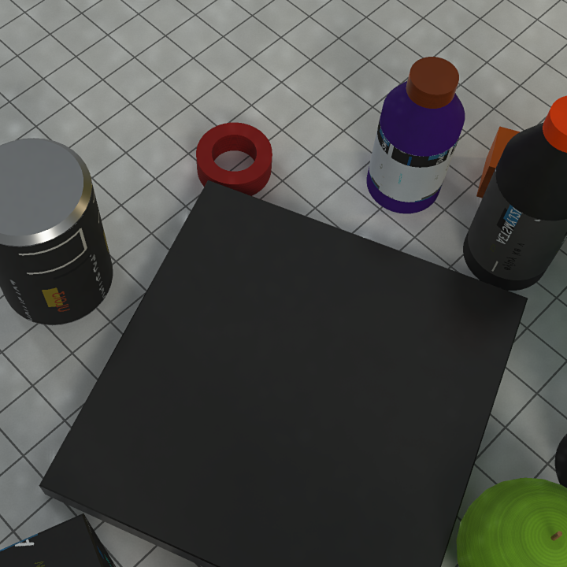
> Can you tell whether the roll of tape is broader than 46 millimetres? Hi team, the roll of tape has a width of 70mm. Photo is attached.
yes
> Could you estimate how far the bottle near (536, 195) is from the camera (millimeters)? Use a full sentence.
The camera sees the bottle near (536, 195) at a depth of 668 millimetres.
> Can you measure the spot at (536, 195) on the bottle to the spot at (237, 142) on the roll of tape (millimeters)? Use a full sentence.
Between the spot at (536, 195) on the bottle and the spot at (237, 142) on the roll of tape, the distance is 293 millimetres.
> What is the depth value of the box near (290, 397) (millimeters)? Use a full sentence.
The depth of the box near (290, 397) is 711 millimetres.
